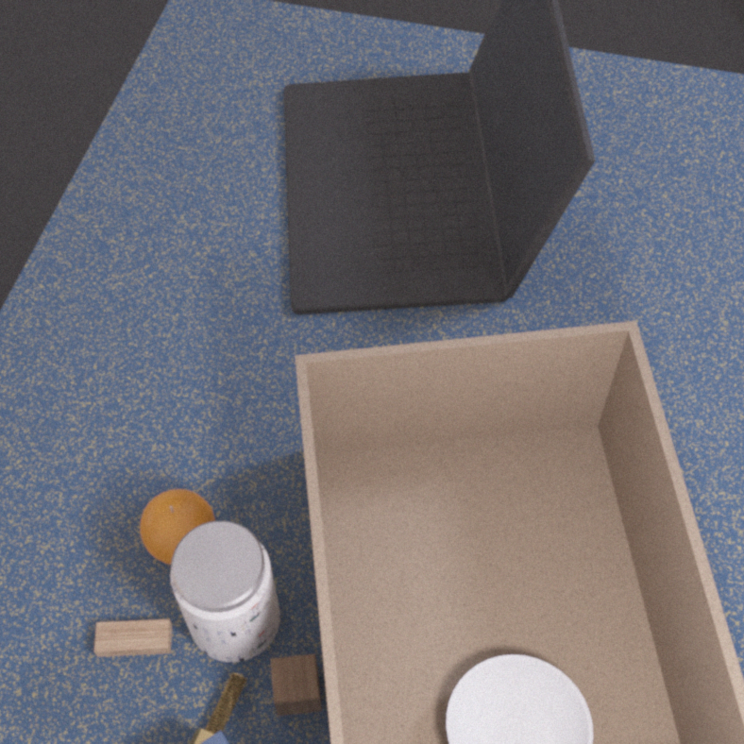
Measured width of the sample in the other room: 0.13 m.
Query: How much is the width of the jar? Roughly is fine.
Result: 0.08 m
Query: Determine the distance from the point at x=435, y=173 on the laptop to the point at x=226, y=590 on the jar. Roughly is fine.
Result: 0.6 m
